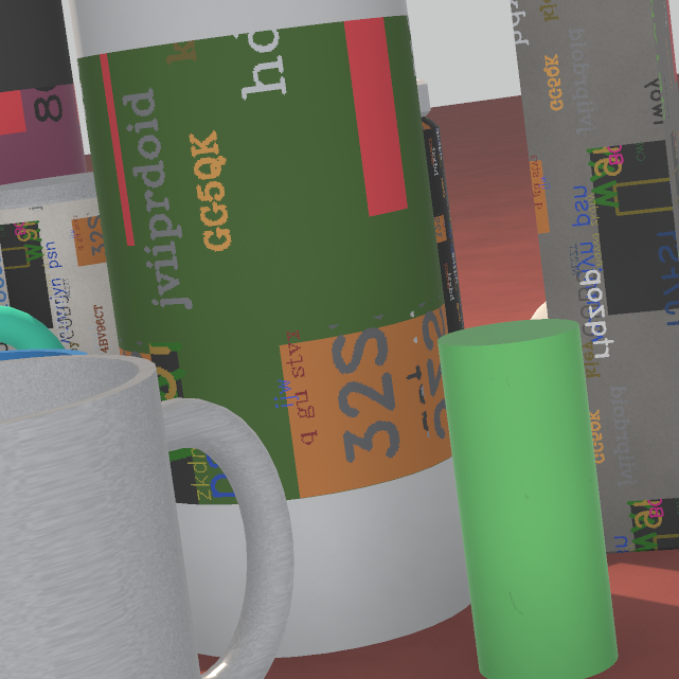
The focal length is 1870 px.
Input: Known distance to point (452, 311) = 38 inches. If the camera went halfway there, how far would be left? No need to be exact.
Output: That comes to 19 inches.
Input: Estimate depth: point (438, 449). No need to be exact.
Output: That's 24 inches.
